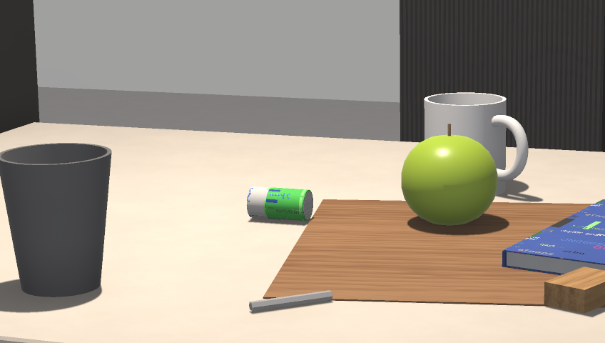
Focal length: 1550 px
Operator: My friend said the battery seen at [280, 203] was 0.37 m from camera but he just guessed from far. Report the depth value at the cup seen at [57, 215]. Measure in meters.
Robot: 1.061
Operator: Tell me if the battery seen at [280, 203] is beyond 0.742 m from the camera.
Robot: Yes.
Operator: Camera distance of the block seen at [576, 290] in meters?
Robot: 1.018
